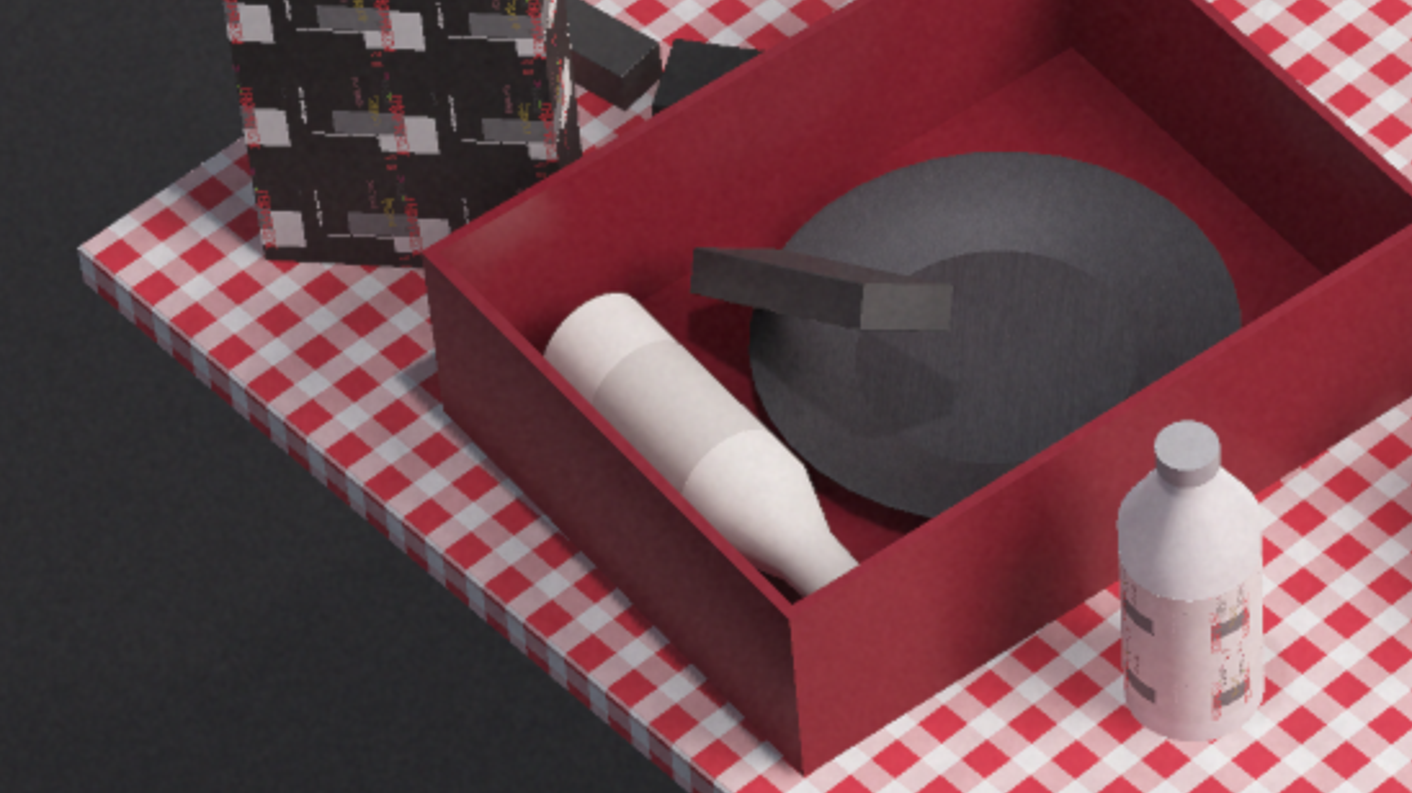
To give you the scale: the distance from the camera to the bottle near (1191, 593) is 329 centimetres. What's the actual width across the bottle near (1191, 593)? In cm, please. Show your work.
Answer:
Distance from the camera ≈ 329.0 cm (your figure)
Edges: (1119, 581), (1261, 581)
Size in pixels = 1261 − 1119 = 142 px
Focal length ≈ 7720 px
Physical size = distance from the camera × size in pixels / focal length = 329.0 × 142 / 7720 = 6.1 cm
